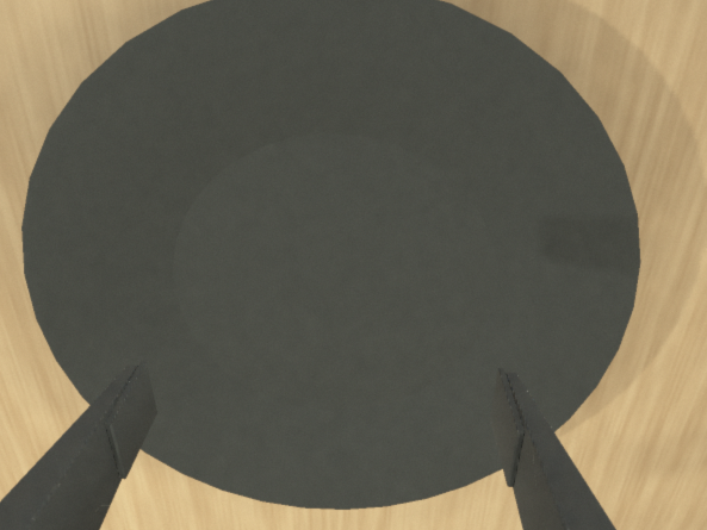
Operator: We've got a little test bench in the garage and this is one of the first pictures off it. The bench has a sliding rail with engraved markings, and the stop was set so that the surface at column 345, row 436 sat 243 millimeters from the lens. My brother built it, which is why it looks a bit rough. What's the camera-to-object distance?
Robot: 243 millimeters
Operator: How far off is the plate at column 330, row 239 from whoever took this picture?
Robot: 200 millimeters
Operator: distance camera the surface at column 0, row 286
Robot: 217 millimeters
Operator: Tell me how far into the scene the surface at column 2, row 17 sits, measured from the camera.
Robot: 169 millimeters
